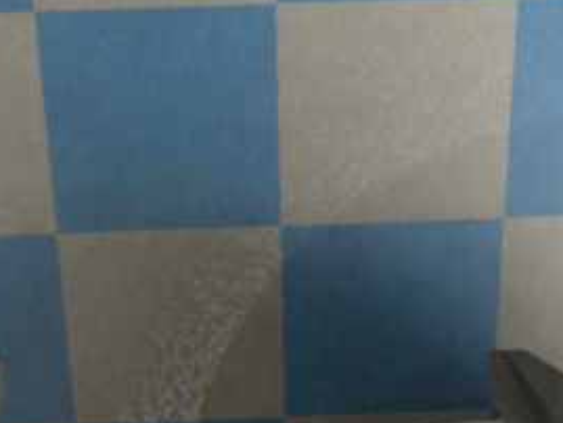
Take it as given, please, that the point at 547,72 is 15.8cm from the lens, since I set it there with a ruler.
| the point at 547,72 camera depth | 15.8cm |
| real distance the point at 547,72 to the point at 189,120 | 5.8cm |
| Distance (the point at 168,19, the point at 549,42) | 6.1cm |
